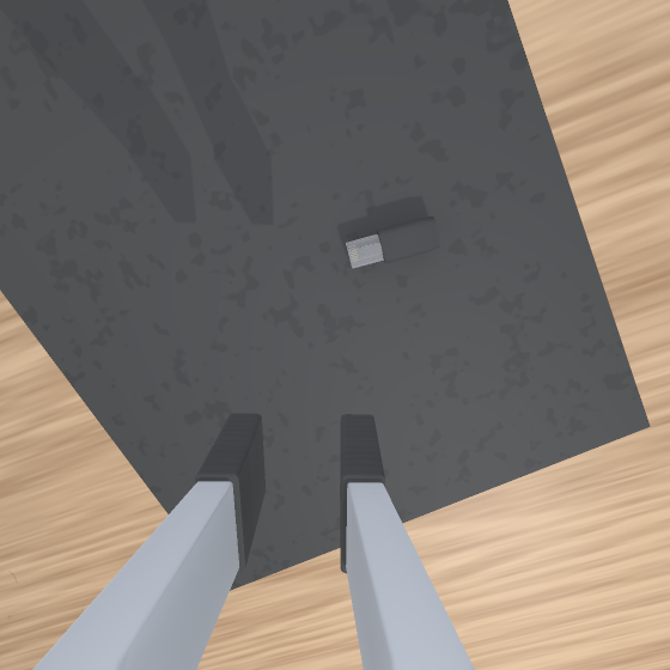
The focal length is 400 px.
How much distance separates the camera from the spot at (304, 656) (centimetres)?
26.8

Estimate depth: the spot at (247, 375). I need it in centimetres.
21

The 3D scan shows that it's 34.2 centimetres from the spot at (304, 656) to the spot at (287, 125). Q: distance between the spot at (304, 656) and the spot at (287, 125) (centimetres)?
34.2

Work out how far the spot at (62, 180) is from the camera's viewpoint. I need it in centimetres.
19.5

